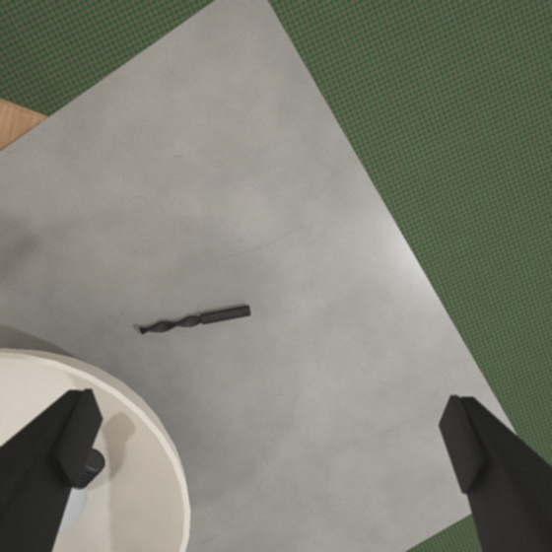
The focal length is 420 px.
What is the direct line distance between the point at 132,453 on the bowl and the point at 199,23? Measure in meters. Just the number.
0.26
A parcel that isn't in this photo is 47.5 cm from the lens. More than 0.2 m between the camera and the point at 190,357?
yes
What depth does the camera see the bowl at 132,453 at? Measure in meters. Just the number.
0.272
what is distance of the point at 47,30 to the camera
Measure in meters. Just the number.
0.97
